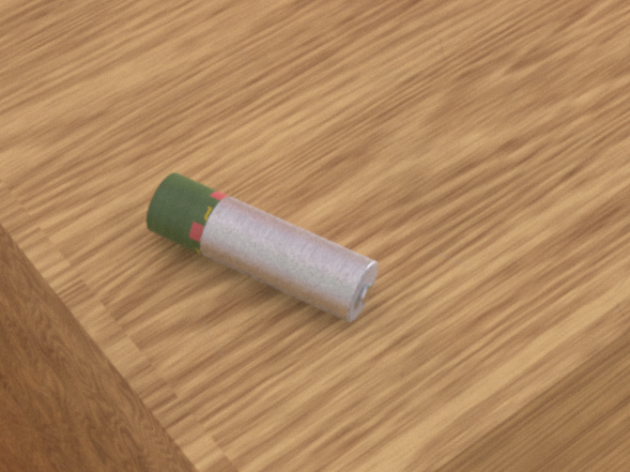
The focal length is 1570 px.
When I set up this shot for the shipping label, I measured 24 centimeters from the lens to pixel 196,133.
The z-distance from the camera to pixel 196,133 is 24 centimeters.
